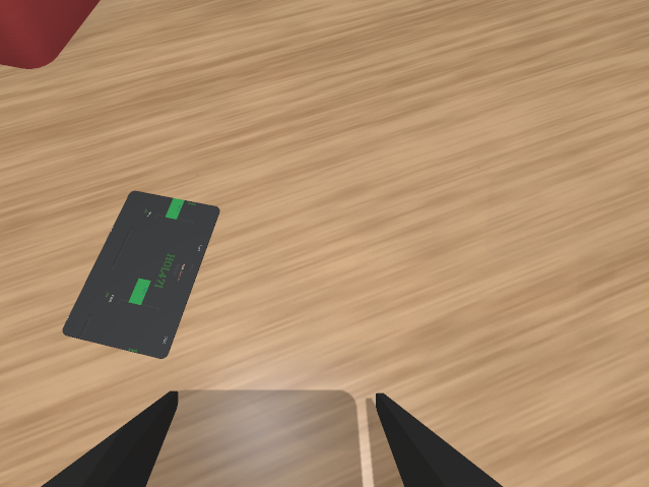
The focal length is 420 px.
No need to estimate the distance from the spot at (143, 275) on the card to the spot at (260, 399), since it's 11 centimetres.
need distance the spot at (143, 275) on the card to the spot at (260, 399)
11 centimetres
